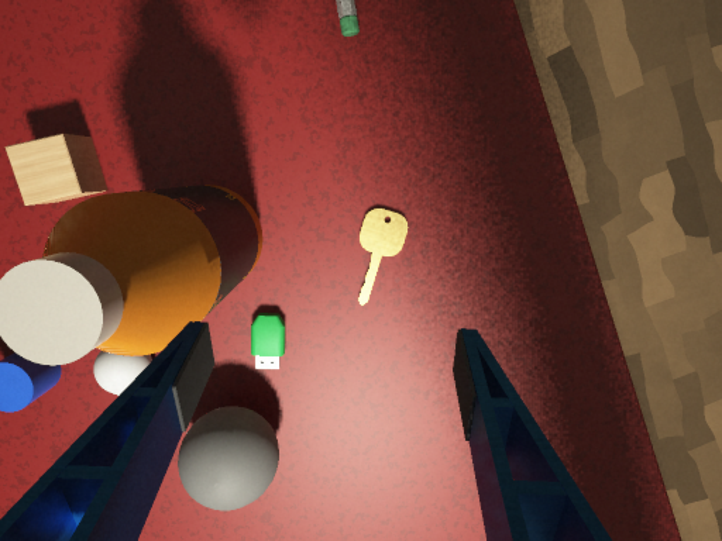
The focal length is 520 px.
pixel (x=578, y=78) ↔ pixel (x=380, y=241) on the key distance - 87 cm
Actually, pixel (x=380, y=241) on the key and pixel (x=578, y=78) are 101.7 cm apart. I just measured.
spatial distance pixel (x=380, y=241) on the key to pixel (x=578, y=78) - 101.7 cm
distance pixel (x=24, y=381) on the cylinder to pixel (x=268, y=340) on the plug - 15.9 cm
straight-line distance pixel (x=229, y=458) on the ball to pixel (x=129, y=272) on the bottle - 17.4 cm
